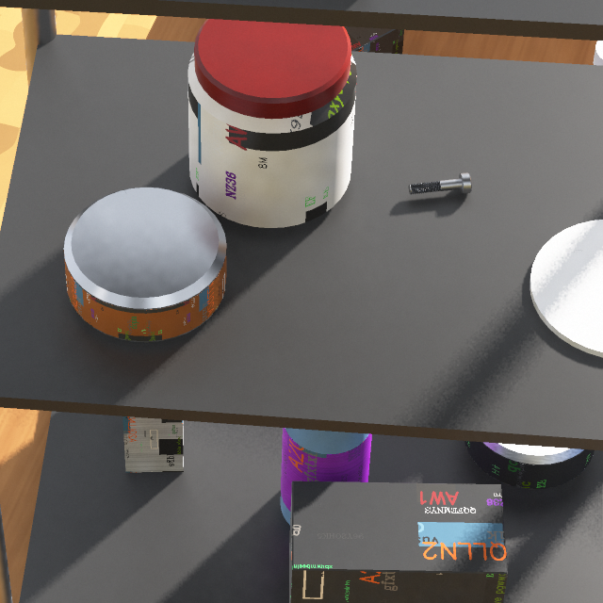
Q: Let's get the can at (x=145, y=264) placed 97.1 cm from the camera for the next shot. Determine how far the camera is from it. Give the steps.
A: Physical size ≈ 8.3 cm
Edge pixels: (65, 264), (226, 264)
Apparent size = 226 - 65 = 161 px
Focal length ≈ 2310 px
Distance = focal length × physical size / apparent size = 2310 × 8.3 / 161 = 119.1 cm
